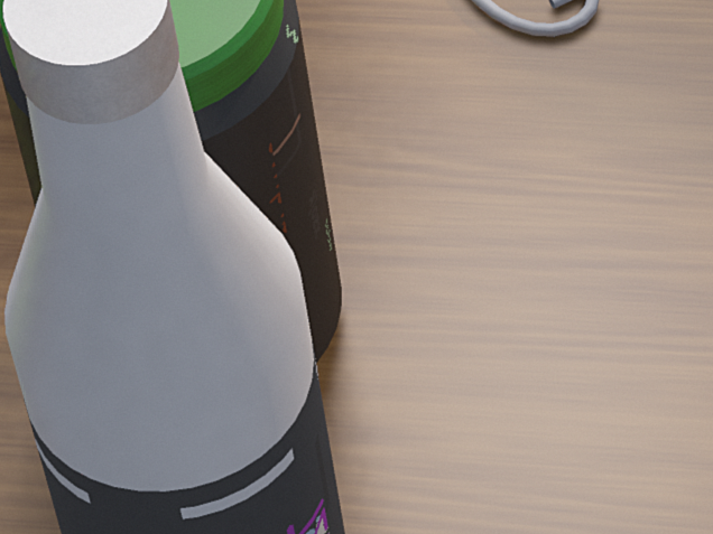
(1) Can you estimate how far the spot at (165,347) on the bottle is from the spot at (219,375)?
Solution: 1.4 centimeters
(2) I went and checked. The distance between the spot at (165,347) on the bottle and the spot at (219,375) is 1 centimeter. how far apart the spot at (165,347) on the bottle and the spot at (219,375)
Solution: 1 centimeter
